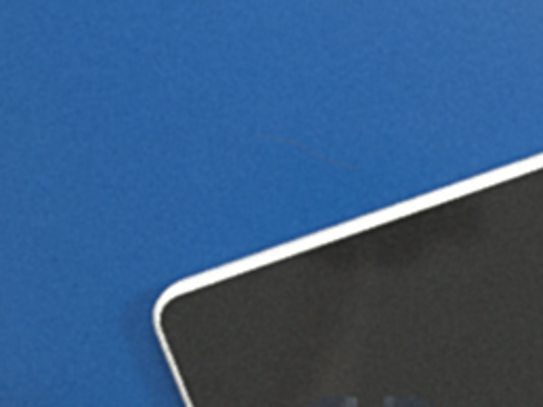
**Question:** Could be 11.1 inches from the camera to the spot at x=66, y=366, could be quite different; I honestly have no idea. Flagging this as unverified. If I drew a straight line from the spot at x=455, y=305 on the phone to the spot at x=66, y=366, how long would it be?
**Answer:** About 4.7 inches.

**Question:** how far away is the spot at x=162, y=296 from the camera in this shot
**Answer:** Approximately 7.3 inches.

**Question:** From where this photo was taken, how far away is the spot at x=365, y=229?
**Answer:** Around 6.8 inches.

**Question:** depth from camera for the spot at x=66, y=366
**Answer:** I'd say 8 inches.

